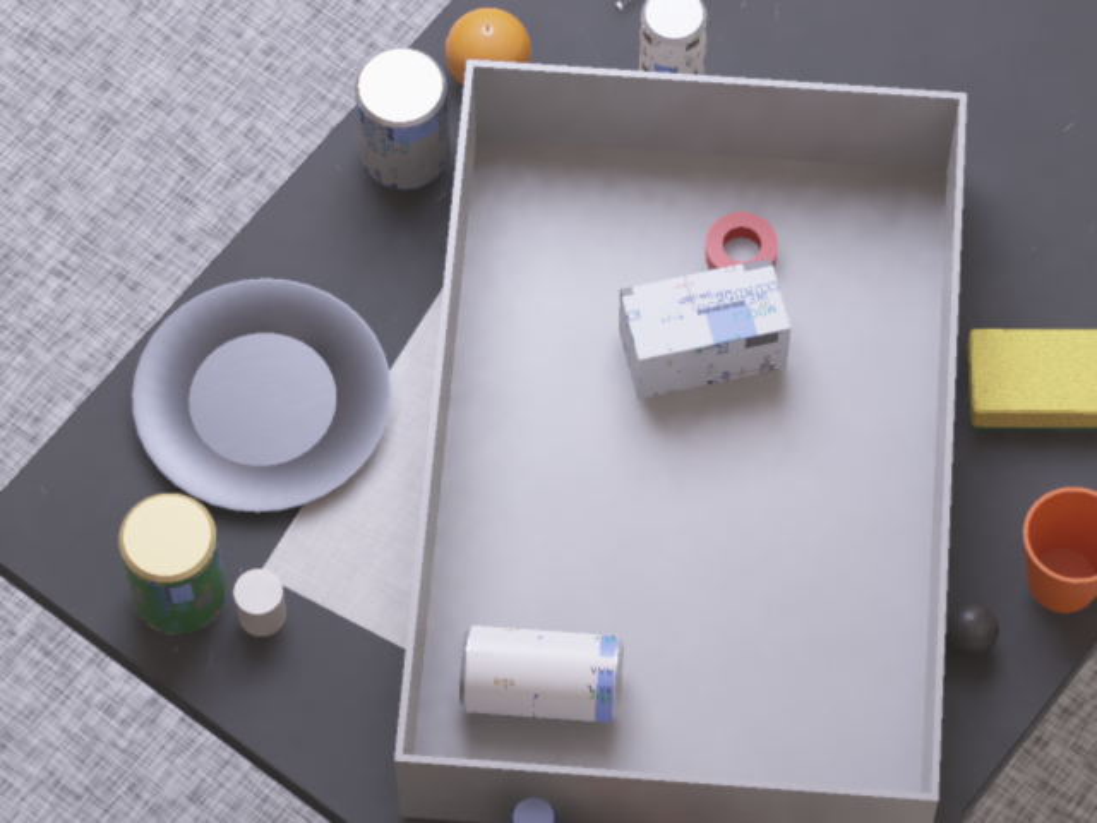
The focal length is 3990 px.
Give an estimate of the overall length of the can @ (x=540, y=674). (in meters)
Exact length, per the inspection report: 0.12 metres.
0.12

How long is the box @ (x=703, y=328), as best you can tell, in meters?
0.13

